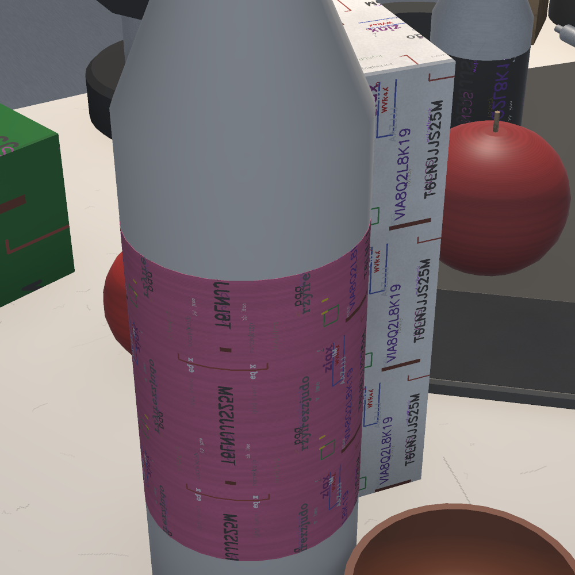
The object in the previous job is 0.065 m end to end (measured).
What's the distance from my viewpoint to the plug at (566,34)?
~0.846 m
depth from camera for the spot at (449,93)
~0.383 m
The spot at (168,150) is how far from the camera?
~0.311 m
